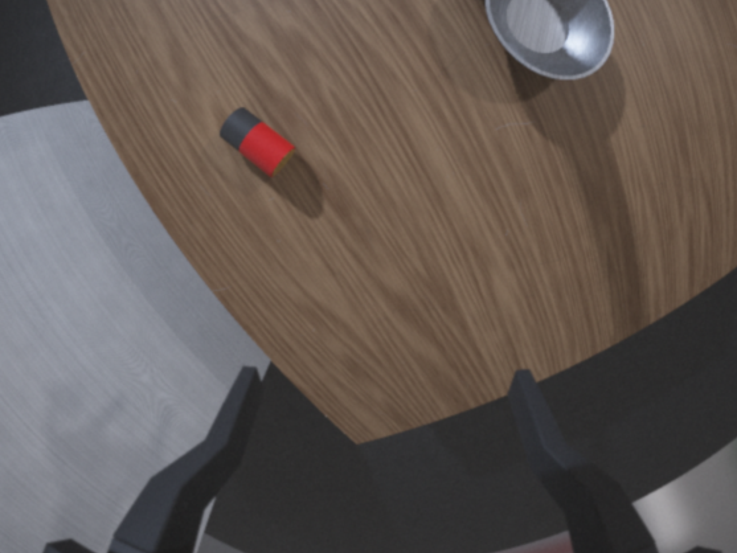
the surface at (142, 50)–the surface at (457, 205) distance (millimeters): 360
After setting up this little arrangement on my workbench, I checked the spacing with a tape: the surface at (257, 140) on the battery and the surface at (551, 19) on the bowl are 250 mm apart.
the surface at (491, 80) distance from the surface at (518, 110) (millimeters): 32
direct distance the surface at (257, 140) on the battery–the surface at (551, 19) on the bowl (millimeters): 250
